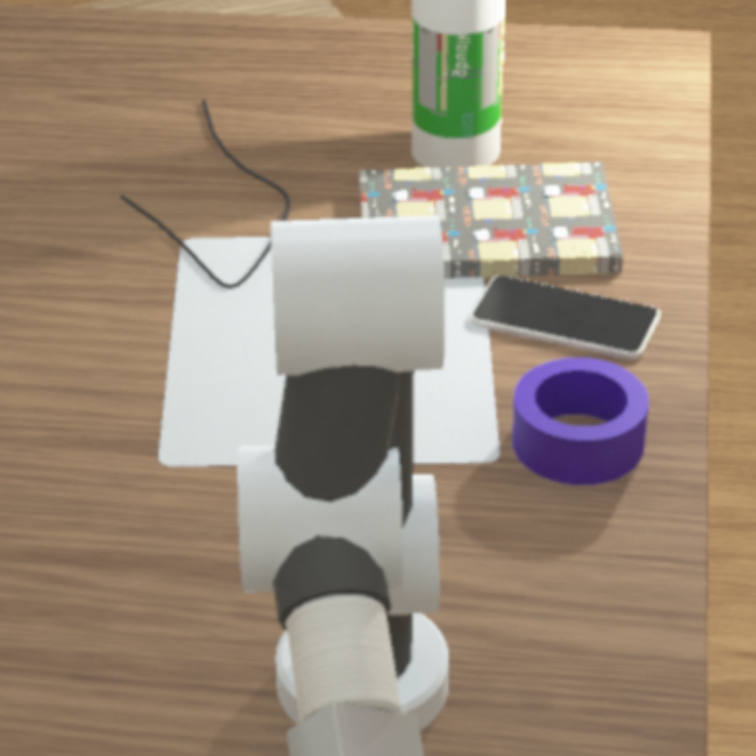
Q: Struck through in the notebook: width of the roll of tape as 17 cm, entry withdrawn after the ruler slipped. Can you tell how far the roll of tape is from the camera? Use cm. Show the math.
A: Physical span ≈ 10.6 cm
Endpoints: (513, 421), (645, 421)
Apparent span = 645 − 513 = 132 px
Focal length ≈ 2140 px
Distance from the camera = focal length × physical span ÷ apparent span = 2140 × 10.6 ÷ 132 = 171.8 cm
